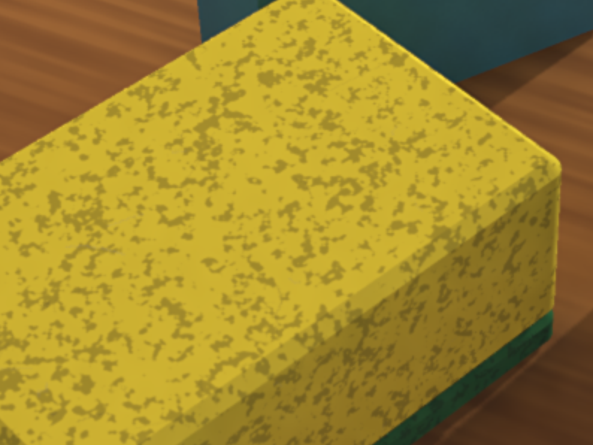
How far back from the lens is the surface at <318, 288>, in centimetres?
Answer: In camera coordinates, the surface at <318, 288> has a depth of 28.1 cm.
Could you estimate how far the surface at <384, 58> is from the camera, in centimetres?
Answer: The distance from the camera to the surface at <384, 58> is 31.2 cm.
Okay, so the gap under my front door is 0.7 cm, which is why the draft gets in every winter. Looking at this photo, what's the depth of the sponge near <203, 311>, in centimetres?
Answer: Relative to the camera, the sponge near <203, 311> sits at a depth of 28 cm.
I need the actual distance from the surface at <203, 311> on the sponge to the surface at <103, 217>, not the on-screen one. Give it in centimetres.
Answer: Straight-line distance, the surface at <203, 311> on the sponge to the surface at <103, 217>: 2.3 cm.
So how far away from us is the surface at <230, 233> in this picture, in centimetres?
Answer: The camera sees the surface at <230, 233> at a depth of 28.9 cm.
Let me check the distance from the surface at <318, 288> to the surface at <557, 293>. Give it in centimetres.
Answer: The 3D distance between the surface at <318, 288> and the surface at <557, 293> comes to 6.2 cm.
